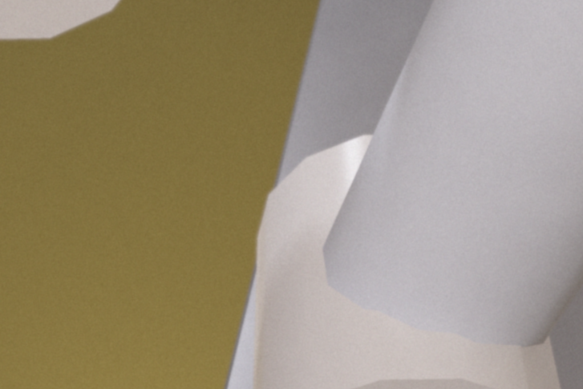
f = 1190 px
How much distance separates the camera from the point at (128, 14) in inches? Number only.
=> 90.5
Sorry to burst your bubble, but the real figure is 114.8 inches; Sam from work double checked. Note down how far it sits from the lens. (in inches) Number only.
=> 114.8
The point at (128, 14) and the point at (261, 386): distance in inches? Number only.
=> 101.4
